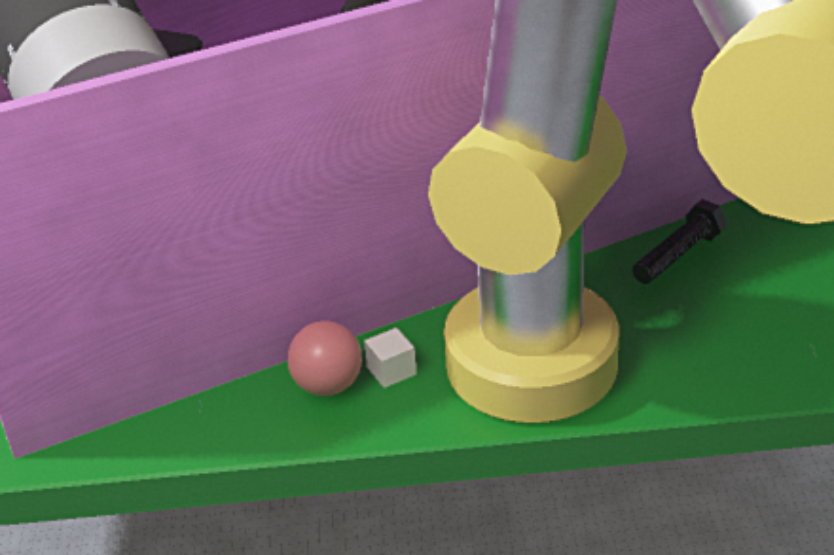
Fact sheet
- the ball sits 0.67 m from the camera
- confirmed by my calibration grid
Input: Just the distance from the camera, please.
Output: 0.67 m
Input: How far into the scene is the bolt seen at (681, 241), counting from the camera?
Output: About 0.765 m
